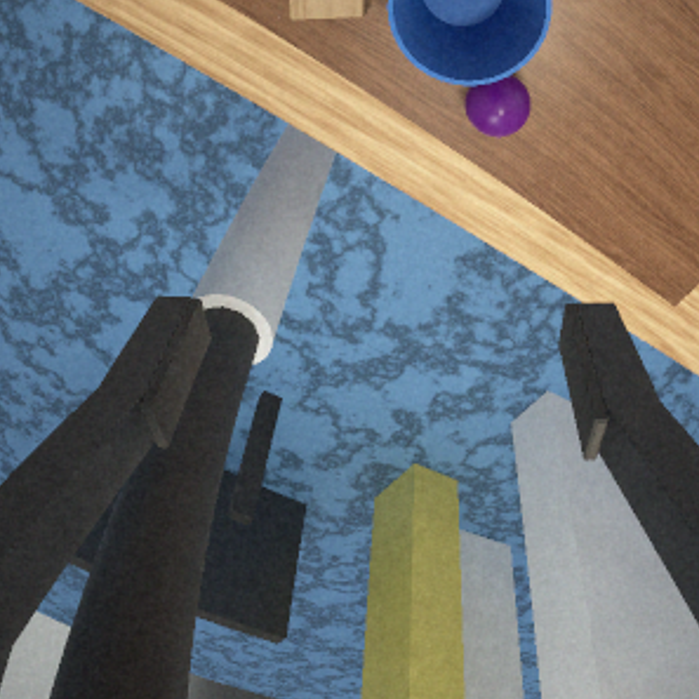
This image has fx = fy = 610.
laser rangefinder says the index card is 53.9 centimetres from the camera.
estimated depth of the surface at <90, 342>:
177.7 centimetres
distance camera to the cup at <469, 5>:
36.6 centimetres
